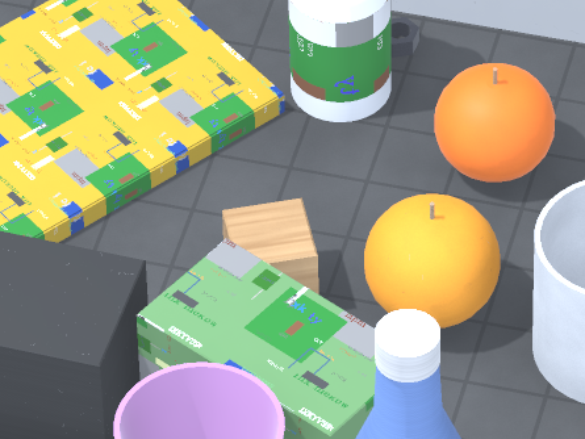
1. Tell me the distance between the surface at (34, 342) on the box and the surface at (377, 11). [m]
My estimate is 0.29 meters.
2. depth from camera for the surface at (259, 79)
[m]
It's roughly 2.95 meters from the lens.
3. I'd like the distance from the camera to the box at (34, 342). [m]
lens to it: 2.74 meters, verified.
Depth: 2.74 meters.
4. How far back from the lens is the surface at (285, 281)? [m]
That's 2.76 meters.
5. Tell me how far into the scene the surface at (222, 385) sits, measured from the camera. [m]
It's 2.71 meters away.
